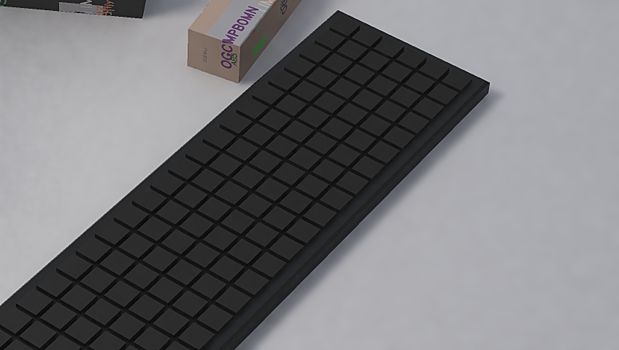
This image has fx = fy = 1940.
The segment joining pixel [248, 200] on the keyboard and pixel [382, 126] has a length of 118 millimeters.
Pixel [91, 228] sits 1237 millimeters from the camera.
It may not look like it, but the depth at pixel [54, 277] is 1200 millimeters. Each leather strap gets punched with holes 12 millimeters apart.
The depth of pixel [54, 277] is 1200 millimeters.
